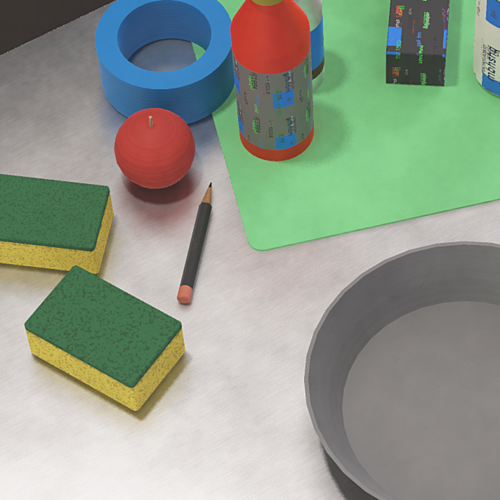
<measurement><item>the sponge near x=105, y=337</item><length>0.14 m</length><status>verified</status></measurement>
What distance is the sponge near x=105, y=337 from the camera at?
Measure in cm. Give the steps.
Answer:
Real size = 14.0 cm (given)
Opposite edges: (43, 301), (168, 372)
Apparent size = √((168 − 43)² + (372 − 301)²) = 144 px
Focal length ≈ 2160 px
Distance from the camera = focal length × real size / apparent size = 2160 × 14.0 / 144 = 210.0 cm
